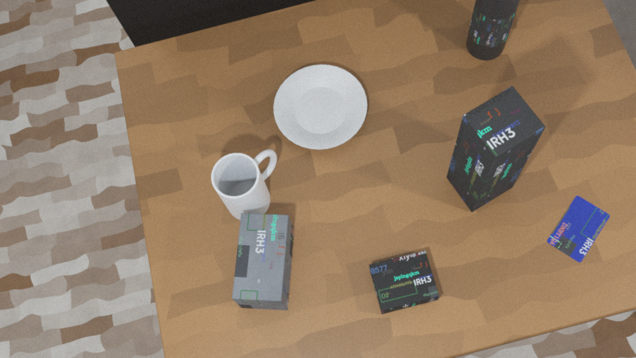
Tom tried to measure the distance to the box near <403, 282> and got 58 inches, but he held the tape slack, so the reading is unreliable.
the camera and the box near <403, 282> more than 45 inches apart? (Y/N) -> N
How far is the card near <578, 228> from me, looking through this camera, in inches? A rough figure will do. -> Close to 39 inches.
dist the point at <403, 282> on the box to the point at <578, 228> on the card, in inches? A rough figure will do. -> That's roughly 10 inches.
